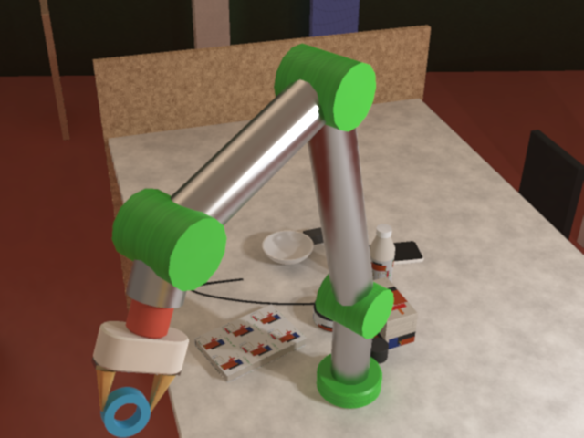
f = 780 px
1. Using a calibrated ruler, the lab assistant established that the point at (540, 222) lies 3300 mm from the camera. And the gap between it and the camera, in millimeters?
3300 mm.
